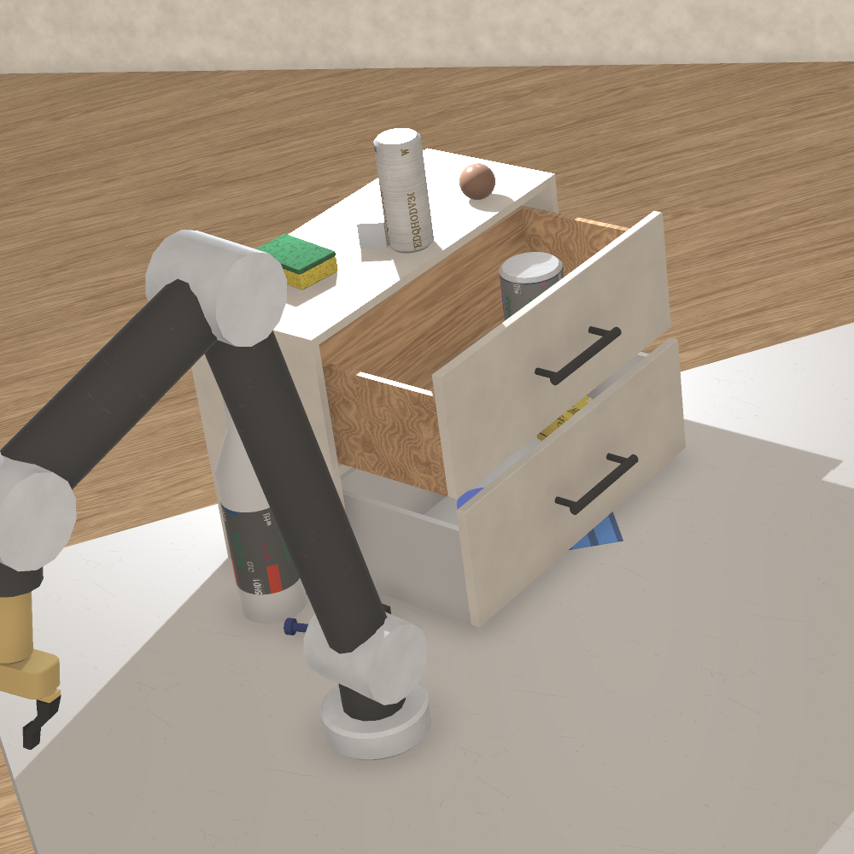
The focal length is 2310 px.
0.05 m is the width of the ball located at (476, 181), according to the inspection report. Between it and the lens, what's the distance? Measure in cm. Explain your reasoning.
Physical size = 5.0 cm, as given
Edges: (459, 181), (494, 181)
Size in the image = 494 - 459 = 35 px
Depth = focal length · physical size / size in the image = 2310 · 5.0 / 35 = 330.0 cm
